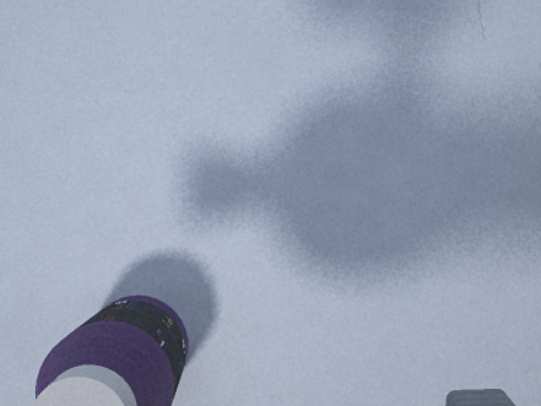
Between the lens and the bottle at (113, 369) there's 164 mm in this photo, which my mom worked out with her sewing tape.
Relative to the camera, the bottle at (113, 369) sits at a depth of 164 mm.
